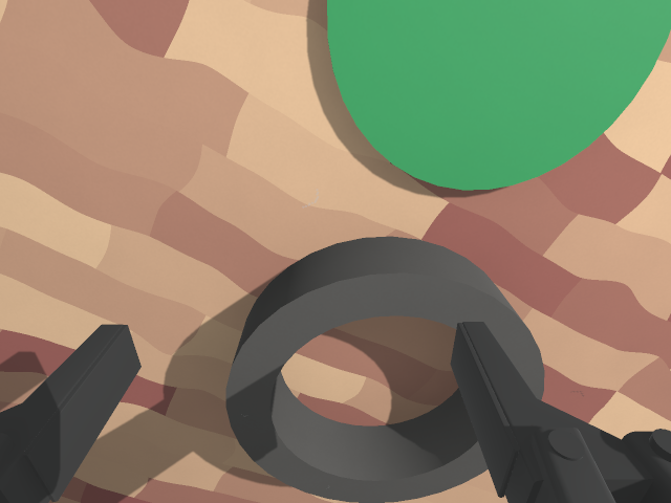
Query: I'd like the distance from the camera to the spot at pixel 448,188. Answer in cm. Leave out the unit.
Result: 12
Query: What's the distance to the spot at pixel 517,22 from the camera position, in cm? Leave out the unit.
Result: 9
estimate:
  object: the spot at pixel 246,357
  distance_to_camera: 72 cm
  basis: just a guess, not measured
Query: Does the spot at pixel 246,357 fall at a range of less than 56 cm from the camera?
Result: yes
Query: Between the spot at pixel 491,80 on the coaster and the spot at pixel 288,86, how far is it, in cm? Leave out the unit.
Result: 5
